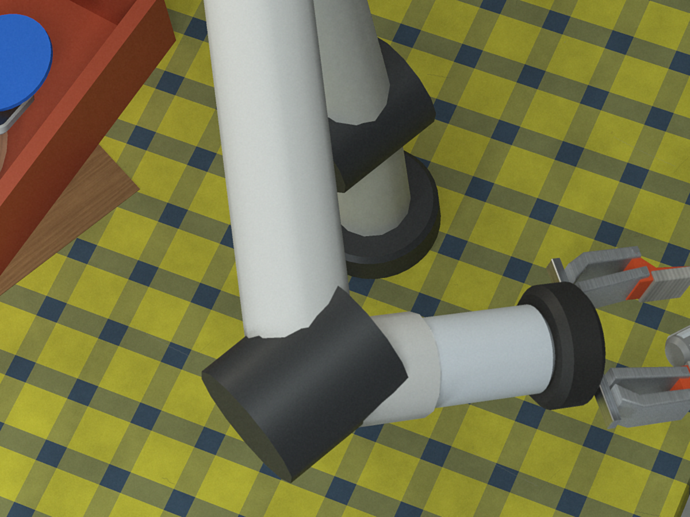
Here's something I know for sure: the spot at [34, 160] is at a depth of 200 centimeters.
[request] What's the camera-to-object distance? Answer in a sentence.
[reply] The range from the camera to the spot at [34, 160] is 200 centimeters.
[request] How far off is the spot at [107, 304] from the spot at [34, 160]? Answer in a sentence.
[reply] Going straight from the spot at [34, 160] to the spot at [107, 304] covers 13 centimeters.
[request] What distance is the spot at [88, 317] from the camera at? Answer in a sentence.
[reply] Measured from the camera, the spot at [88, 317] is 202 centimeters away.
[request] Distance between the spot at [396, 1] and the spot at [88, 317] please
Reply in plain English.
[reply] Straight-line distance, the spot at [396, 1] to the spot at [88, 317]: 37 centimeters.
